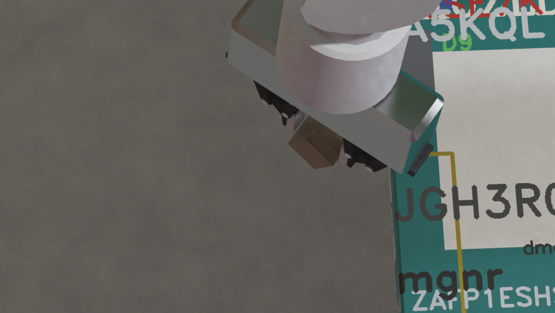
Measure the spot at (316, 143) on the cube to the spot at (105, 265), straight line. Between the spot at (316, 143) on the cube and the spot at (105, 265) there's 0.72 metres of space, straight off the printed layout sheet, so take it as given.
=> 0.72 metres.
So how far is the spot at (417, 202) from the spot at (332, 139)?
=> 0.08 metres.
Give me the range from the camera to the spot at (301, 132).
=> 1.08 metres.
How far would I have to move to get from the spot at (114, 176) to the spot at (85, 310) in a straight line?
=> 0.1 metres.
